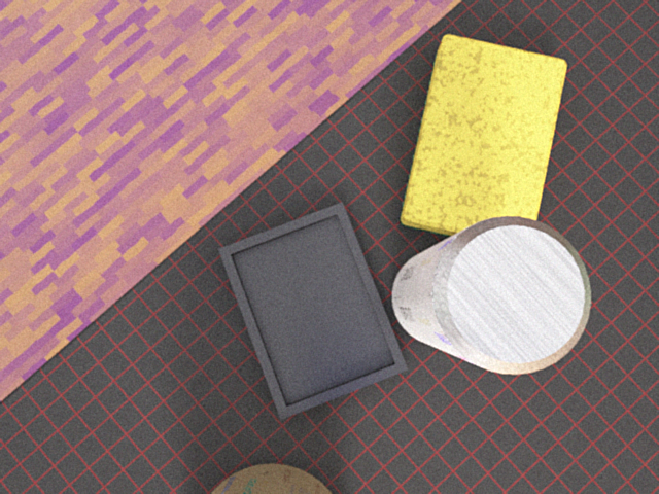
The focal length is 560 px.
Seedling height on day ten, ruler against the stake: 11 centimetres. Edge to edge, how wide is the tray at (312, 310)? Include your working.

Depth ≈ 30.6 cm
Endpoints: (249, 334), (374, 285)
Size in pixels = √((374 − 249)² + (334 − 285)²) = 134 px
Real size = depth × size in pixels ÷ focal length = 30.6 × 134 ÷ 560 = 7.3 cm
